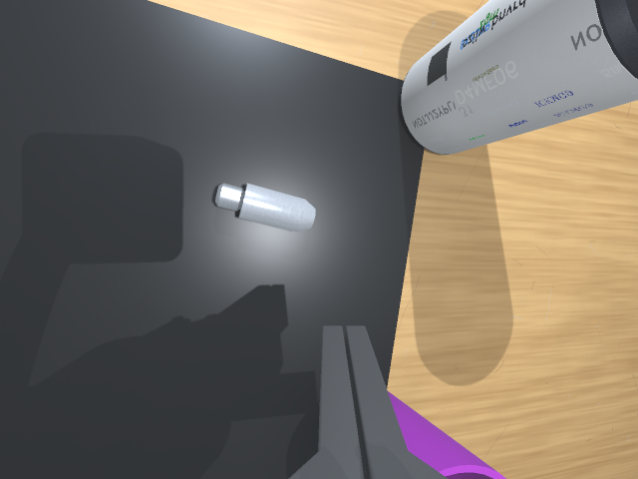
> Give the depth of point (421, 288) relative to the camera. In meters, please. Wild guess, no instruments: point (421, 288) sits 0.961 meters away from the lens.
0.223 meters.
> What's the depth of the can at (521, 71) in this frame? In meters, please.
0.128 meters.
